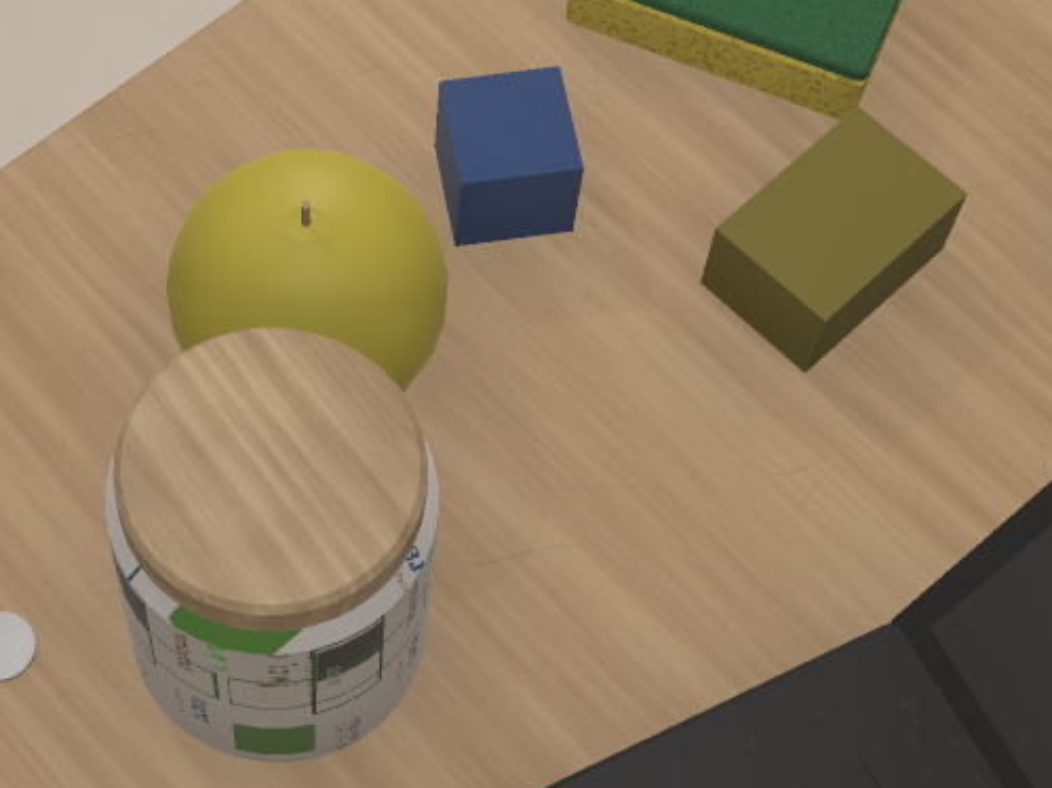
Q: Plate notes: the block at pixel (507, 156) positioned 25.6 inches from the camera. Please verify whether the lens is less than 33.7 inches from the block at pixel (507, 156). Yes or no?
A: Yes.
